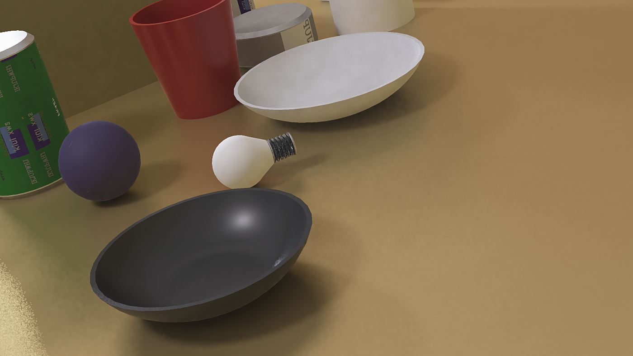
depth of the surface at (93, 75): 88.2 centimetres
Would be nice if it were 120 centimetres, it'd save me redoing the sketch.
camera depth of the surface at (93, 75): 88.2 centimetres
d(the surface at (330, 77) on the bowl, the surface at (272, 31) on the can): 9 centimetres
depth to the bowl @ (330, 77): 79.9 centimetres
